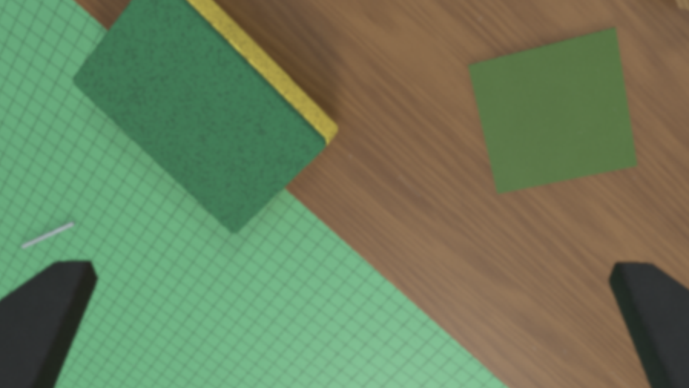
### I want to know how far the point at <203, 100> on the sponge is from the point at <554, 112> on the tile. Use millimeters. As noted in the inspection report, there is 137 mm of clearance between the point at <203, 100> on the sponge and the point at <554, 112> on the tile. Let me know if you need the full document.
137 mm.

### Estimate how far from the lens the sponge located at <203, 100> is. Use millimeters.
About 241 mm.

